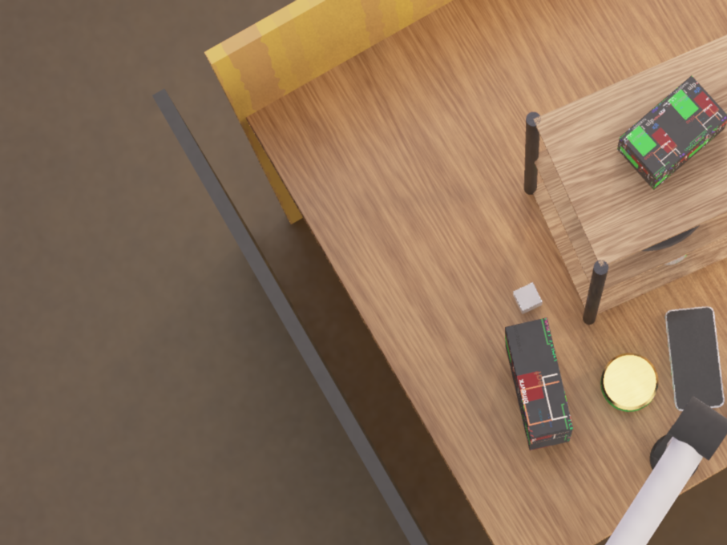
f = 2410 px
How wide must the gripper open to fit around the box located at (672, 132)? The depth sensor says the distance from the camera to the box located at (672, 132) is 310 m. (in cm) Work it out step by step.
310 m can't be right, so I'll go by the picture.
Distance from the camera ≈ 309.8 cm
Edge pixels: (652, 109), (693, 156)
Size in pixels = √((693 - 652)² + (156 - 109)²) = 62 px
Real size = distance from the camera · size in pixels / focal length = 309.8 · 62 / 2410 = 8.0 cm
